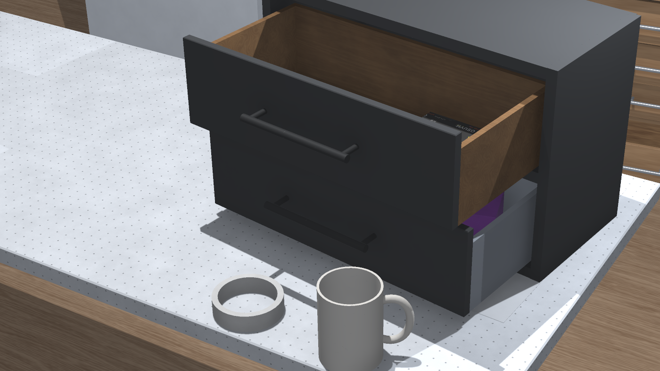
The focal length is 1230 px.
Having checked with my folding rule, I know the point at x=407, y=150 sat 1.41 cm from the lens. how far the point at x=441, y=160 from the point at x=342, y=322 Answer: Roughly 0.22 m.
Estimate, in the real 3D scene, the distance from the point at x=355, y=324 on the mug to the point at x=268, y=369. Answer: Around 1.41 m.
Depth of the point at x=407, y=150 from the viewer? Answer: Roughly 1.41 m. The 1.41 cm figure must have the wrong number or unit.
